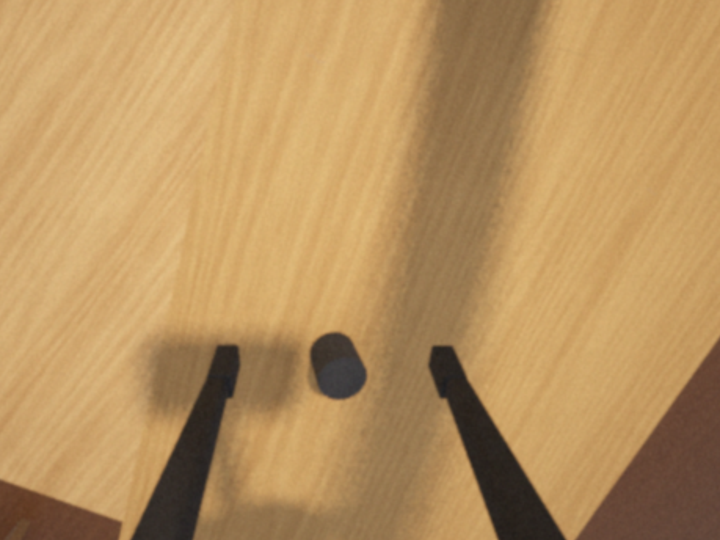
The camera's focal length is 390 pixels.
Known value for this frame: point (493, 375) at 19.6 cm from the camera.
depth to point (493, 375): 19.6 cm
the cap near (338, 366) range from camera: 14.6 cm
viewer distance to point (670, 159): 17.8 cm
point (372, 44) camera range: 12.8 cm
